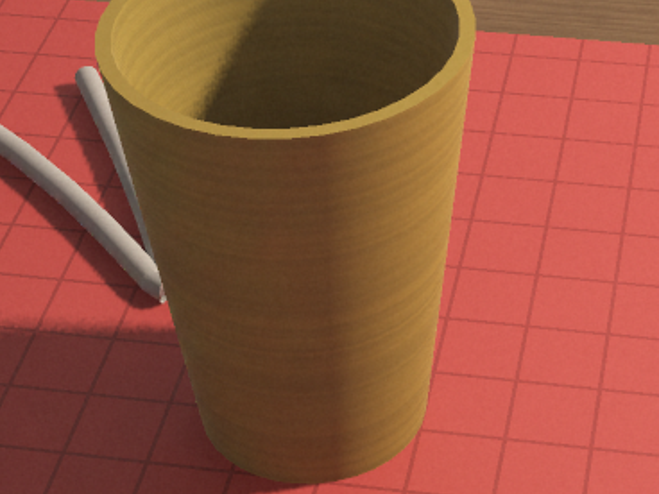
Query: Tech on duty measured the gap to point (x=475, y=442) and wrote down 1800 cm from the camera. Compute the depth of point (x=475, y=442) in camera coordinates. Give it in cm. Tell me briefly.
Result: Roughly 40.2 cm. The 1800 cm figure must have the wrong number or unit.
